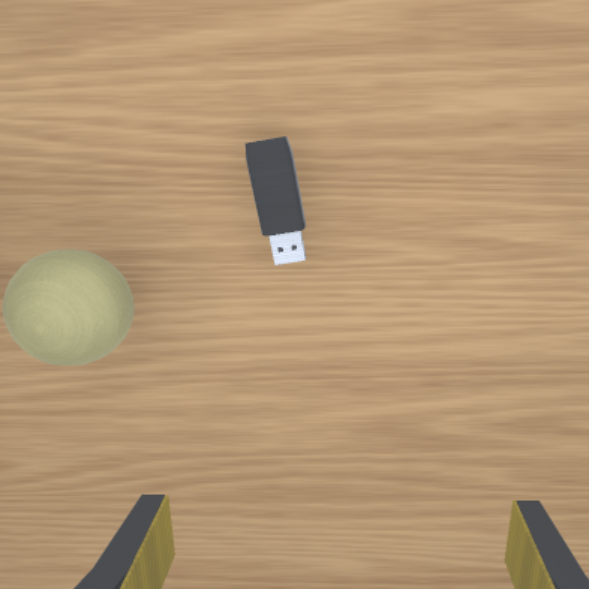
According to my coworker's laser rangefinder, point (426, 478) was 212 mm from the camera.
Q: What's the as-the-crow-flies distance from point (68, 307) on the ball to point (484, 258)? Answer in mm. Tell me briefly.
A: Straight line: 135 mm.
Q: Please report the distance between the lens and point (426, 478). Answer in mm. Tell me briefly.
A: 212 mm.
